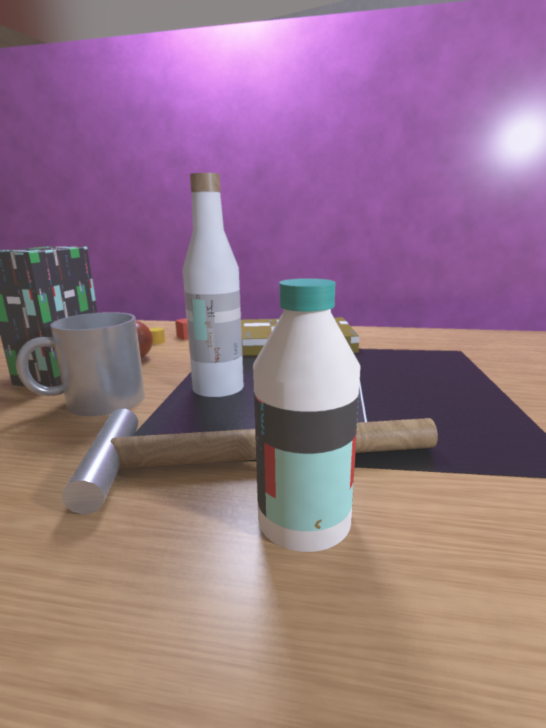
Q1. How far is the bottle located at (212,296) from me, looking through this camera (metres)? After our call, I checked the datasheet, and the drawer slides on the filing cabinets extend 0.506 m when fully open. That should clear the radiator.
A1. 0.423 m

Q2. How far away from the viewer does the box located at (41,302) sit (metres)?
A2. 0.459 m

